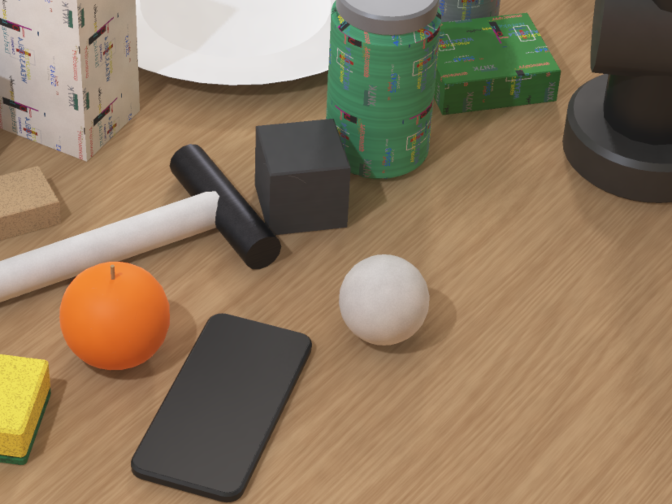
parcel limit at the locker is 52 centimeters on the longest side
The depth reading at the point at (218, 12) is 142.1 centimeters.
